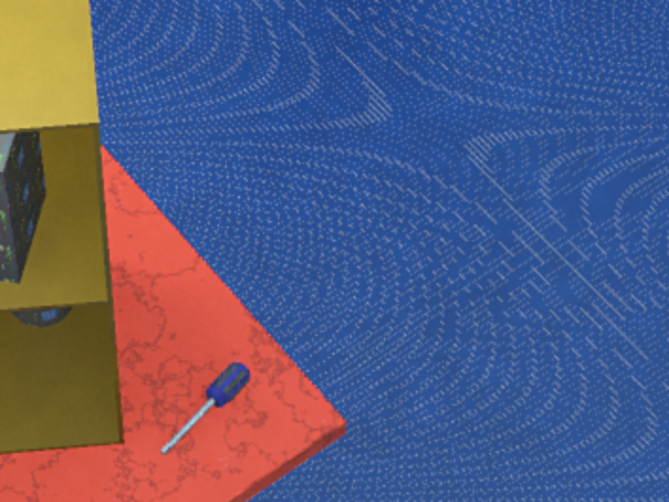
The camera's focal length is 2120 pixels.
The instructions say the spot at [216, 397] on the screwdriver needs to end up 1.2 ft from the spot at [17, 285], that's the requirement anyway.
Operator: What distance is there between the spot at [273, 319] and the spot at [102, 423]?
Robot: approx. 3.7 ft
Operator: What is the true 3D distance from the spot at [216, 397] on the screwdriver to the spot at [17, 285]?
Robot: approx. 1 ft
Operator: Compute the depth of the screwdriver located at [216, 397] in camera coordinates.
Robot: approx. 6.9 ft
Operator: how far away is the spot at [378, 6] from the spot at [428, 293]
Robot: approx. 1.9 ft
